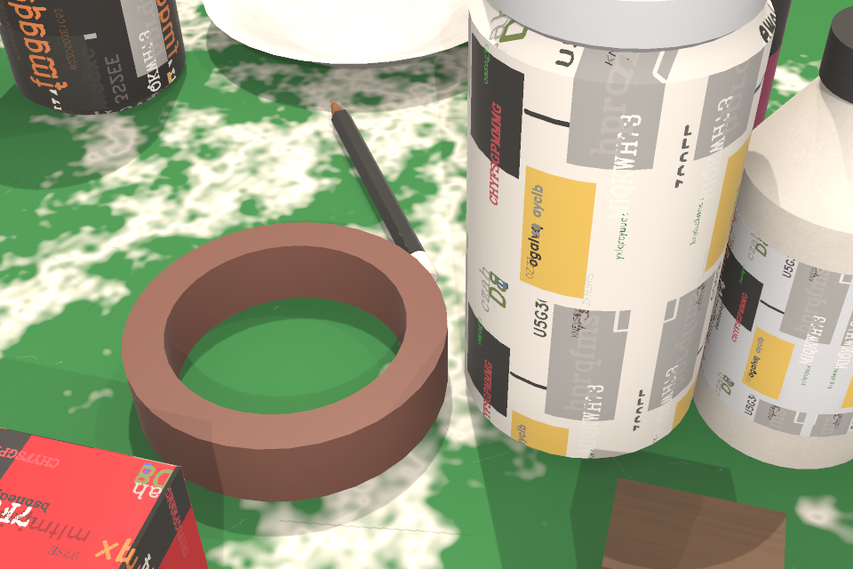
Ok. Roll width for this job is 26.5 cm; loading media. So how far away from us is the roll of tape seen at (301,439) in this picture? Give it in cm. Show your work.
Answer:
Real size ≈ 9.8 cm
Opposite edges: (125, 367), (447, 357)
Size in the image = sqrt((447 - 125)^2 + (367 - 357)^2) = 322 px
Focal length ≈ 1070 px
Distance from the camera = focal length * real size / size in the image = 1070 * 9.8 / 322 = 32.6 cm
